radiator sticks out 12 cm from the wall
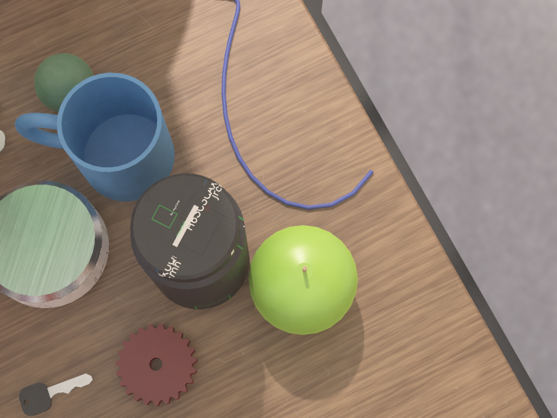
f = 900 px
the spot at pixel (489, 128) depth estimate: 110.5 cm
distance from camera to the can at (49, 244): 60.7 cm
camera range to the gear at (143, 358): 61.4 cm
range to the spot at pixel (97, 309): 63.1 cm
